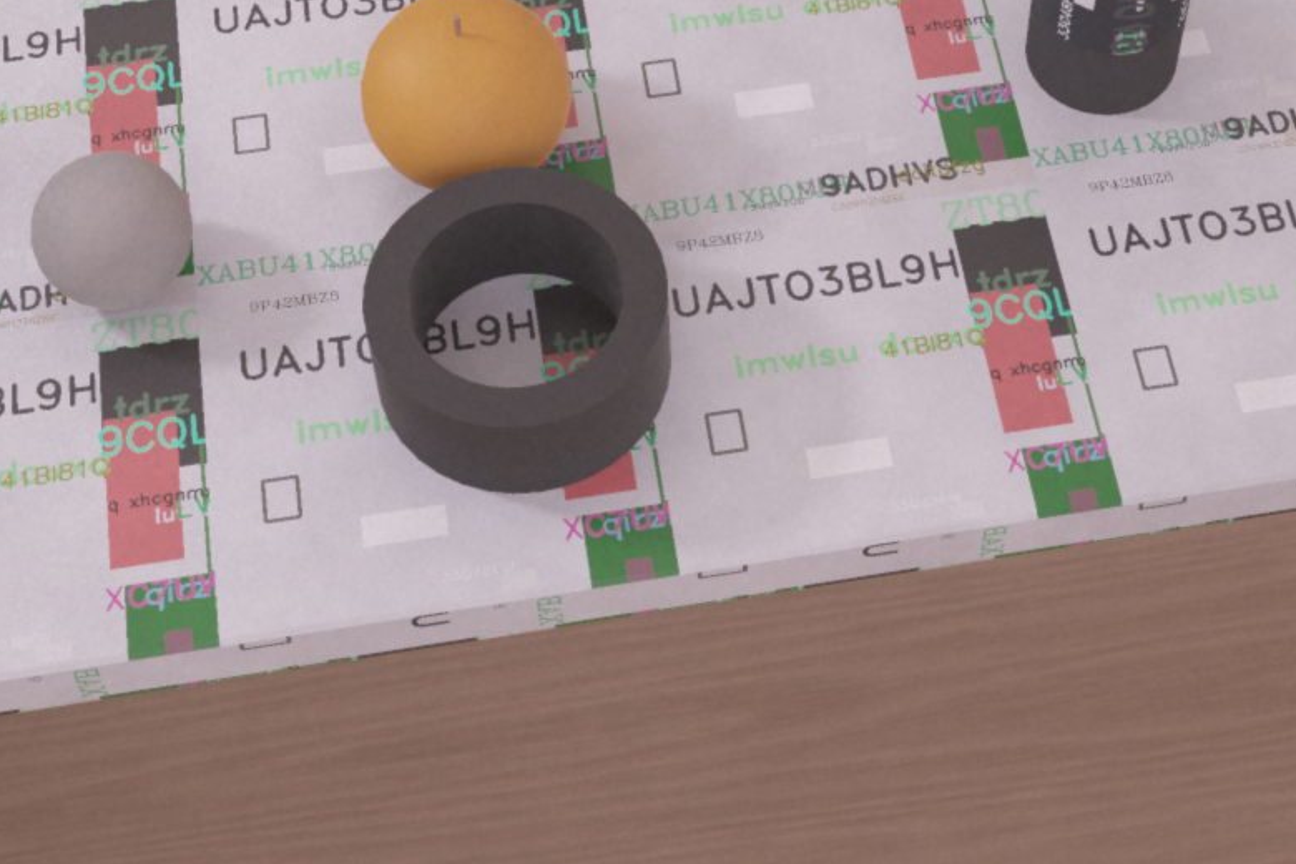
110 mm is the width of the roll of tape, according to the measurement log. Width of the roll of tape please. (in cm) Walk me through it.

Physical span = 11.0 cm, as given
So the width is 11.0 cm.
